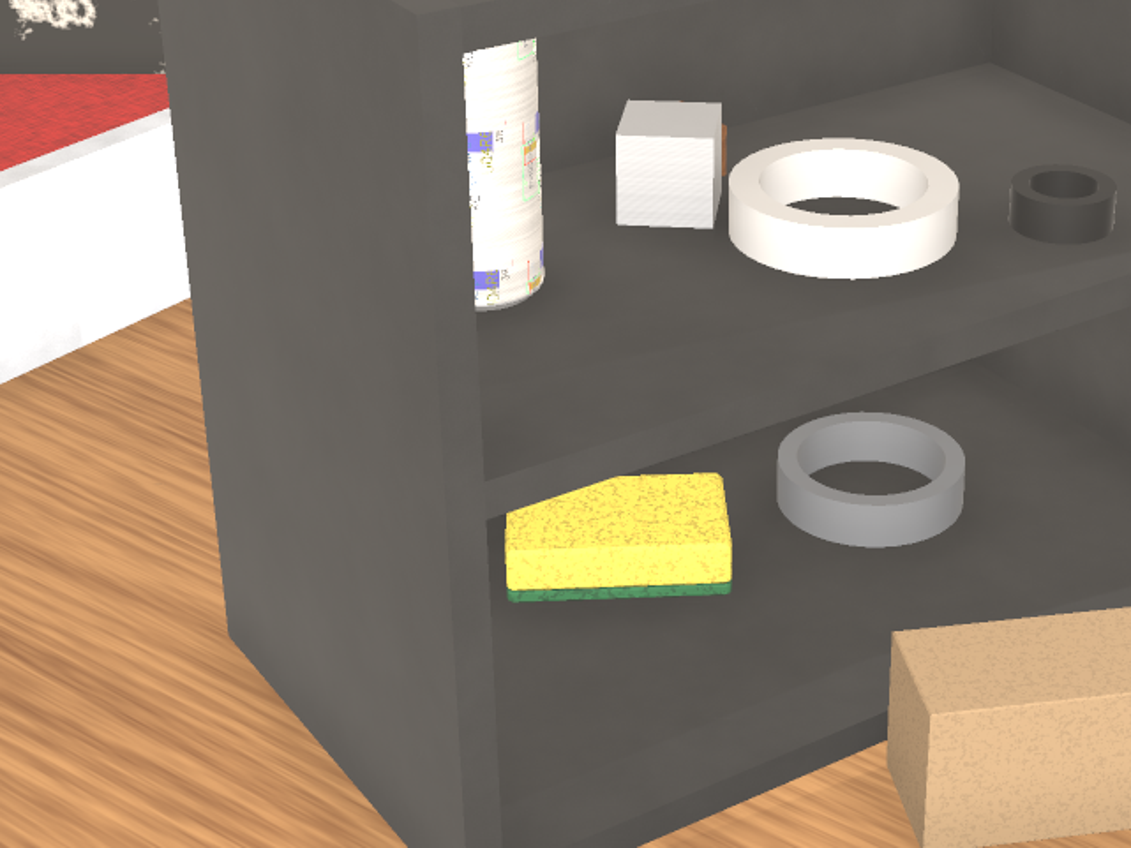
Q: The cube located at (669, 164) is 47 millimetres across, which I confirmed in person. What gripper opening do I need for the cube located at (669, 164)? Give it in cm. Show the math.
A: Physical span = 4.7 cm (given)
No estimate is needed, so the answer is 4.7 cm.
